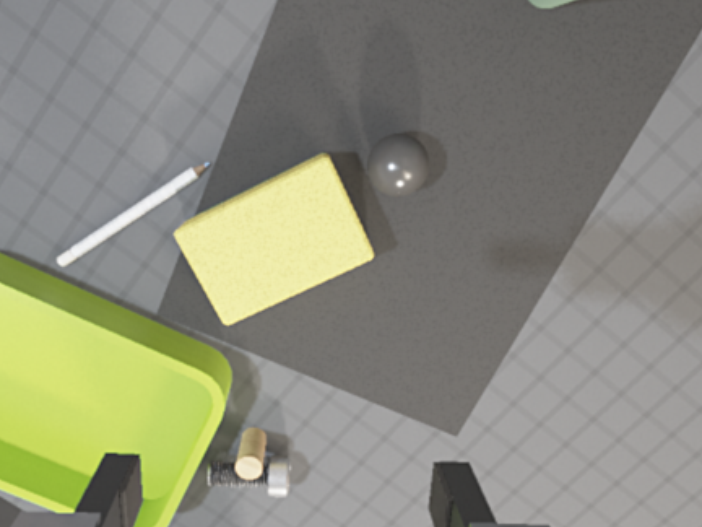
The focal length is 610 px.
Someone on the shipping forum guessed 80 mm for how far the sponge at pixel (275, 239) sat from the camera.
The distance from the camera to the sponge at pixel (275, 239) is 396 mm.
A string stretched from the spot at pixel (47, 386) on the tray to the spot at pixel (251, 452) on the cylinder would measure 168 mm.
